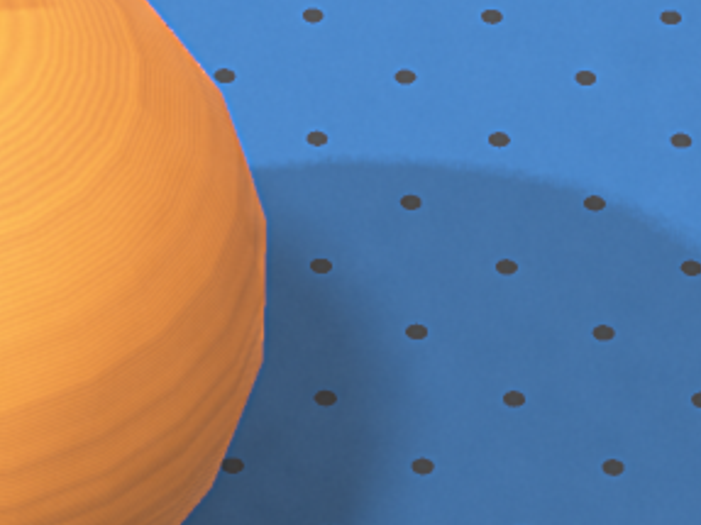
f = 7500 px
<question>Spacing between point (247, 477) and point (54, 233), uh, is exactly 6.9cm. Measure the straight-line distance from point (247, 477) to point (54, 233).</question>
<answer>6.9cm</answer>
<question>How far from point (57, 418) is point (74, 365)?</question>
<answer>Roughly 0.5cm</answer>
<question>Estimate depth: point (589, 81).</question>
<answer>Roughly 79.6cm</answer>
